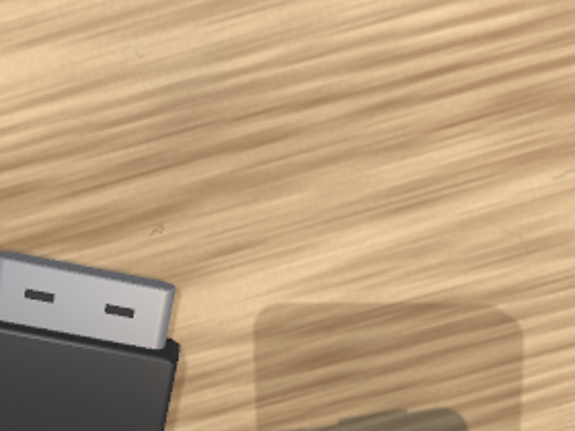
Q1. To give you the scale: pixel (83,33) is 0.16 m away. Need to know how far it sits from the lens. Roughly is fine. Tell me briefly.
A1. The depth at pixel (83,33) is 0.16 m.

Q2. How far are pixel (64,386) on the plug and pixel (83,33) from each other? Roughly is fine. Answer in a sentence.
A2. Between pixel (64,386) on the plug and pixel (83,33), the distance is 0.05 m.

